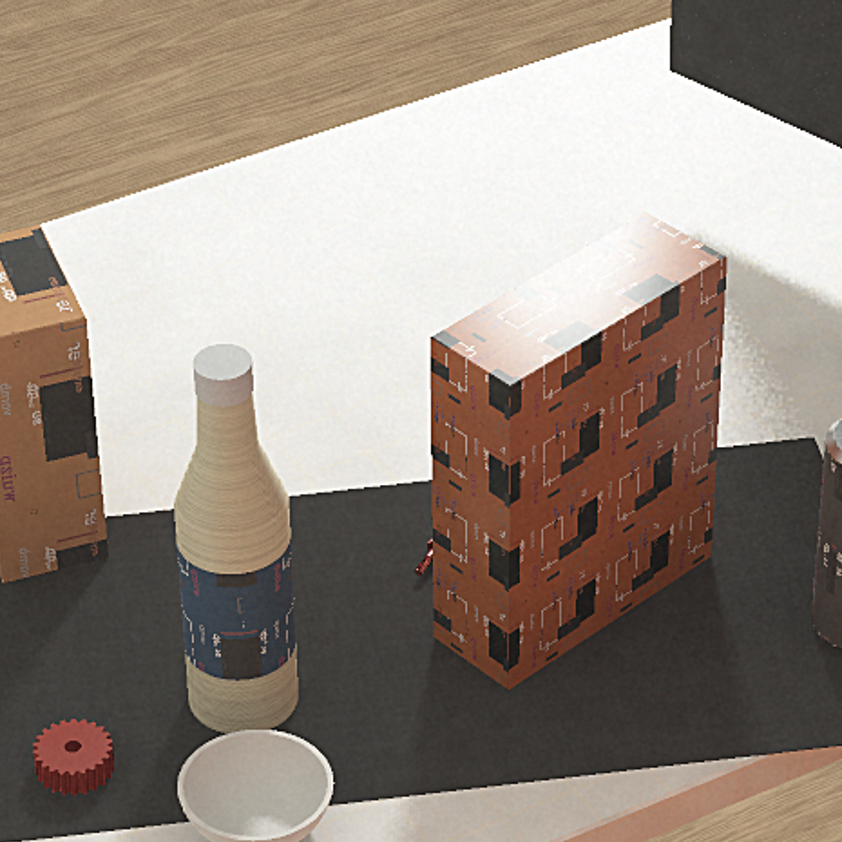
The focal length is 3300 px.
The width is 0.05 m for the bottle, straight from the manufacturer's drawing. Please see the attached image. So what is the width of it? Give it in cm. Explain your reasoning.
Actual size = 5.0 cm (given)
Answer: 5.0 cm
